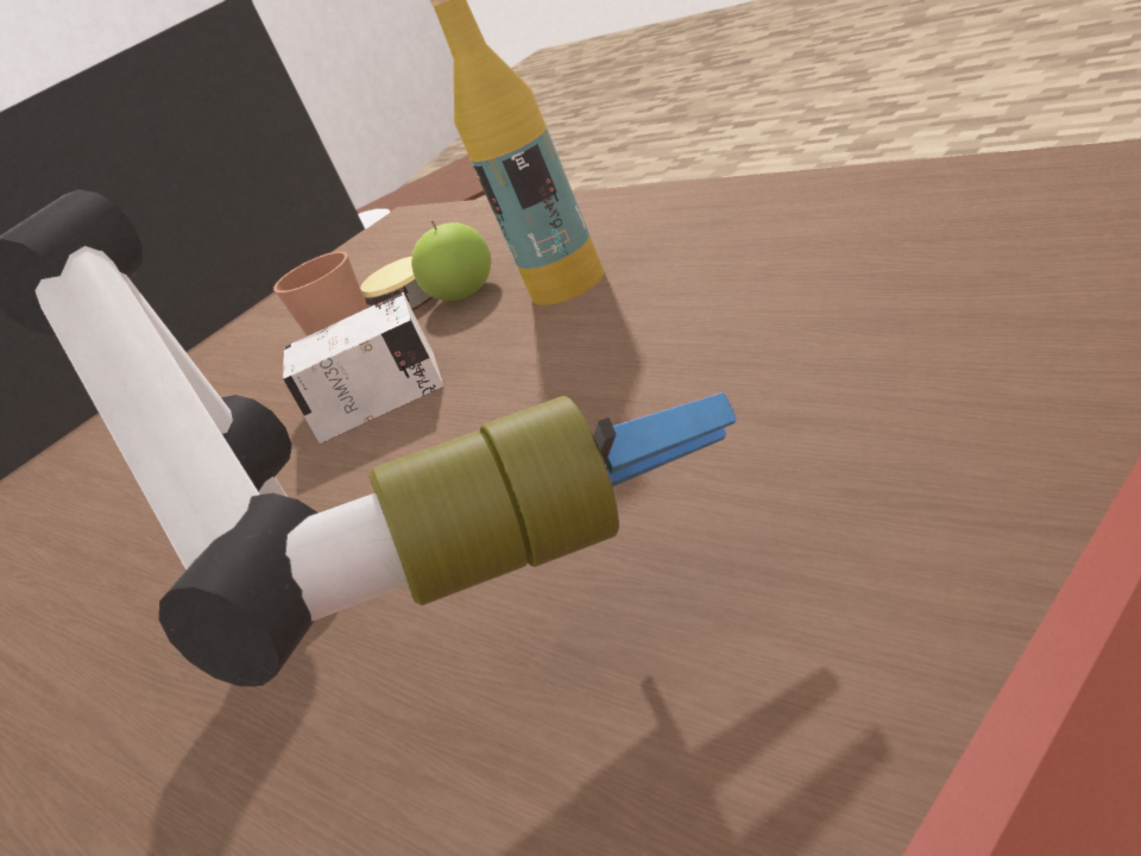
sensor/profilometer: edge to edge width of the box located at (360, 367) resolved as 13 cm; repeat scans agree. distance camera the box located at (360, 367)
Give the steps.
True size = 13.0 cm (as stated)
Edge pixels: (293, 399), (425, 338)
Apparent size = √((425 - 293)² + (399 - 338)²) = 145 px
Focal length ≈ 1140 px
Distance from the camera = focal length × true size / apparent size = 1140 × 13.0 / 145 = 102.2 cm
